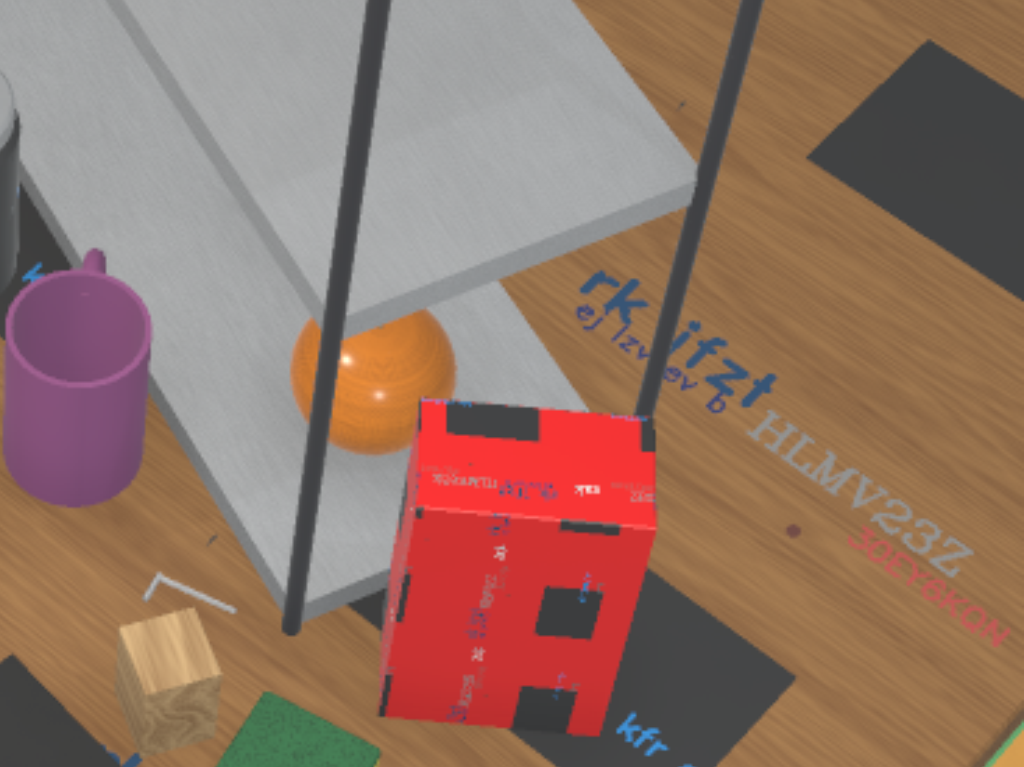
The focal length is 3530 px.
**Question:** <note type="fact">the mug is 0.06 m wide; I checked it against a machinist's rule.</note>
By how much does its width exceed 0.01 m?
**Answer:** 0.05 m

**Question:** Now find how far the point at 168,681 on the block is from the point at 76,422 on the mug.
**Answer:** 0.13 m

